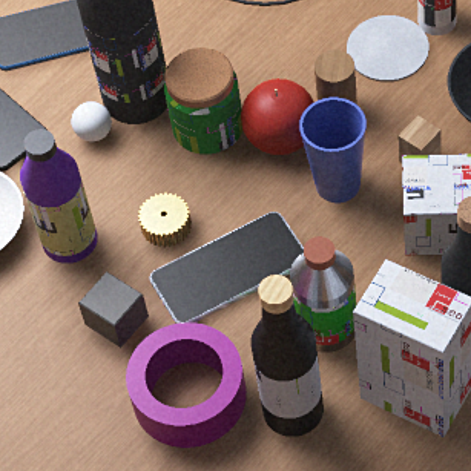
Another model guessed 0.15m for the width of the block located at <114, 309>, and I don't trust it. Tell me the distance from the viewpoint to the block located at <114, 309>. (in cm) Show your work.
Actual size ≈ 6.0 cm
Endpoints: (91, 290), (137, 328)
Size in the image = √((137 − 91)² + (328 − 290)²) = 60 px
Focal length ≈ 1870 px
Distance from the camera = focal length × actual size / size in the image = 1870 × 6.0 / 60 = 187.0 cm
